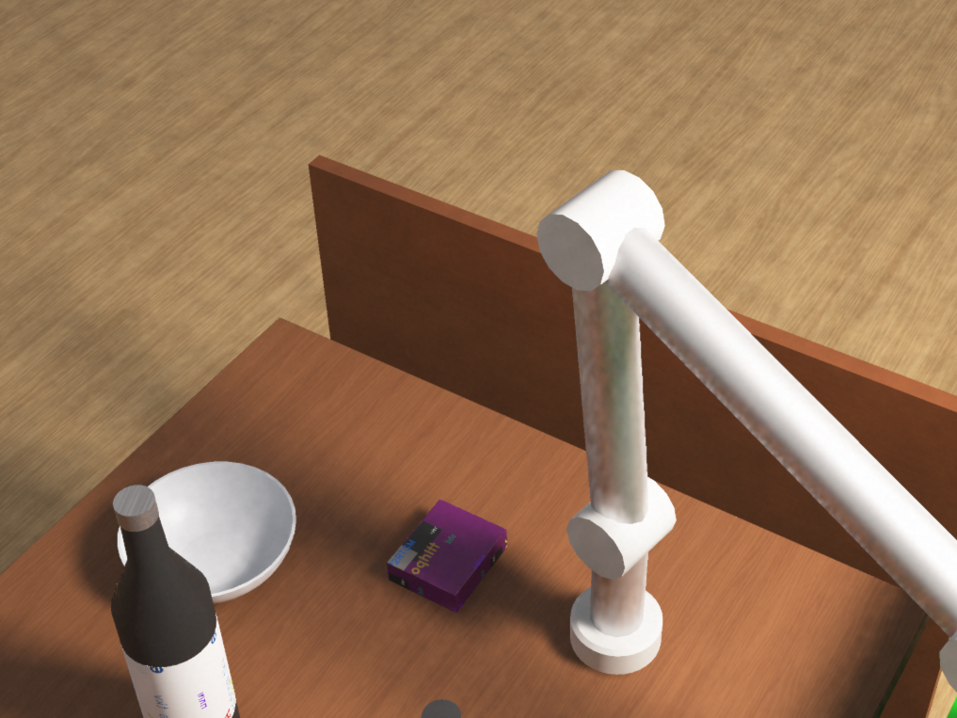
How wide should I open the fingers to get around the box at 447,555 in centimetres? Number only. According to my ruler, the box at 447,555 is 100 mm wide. 10
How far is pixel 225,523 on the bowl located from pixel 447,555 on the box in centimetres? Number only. 27.9
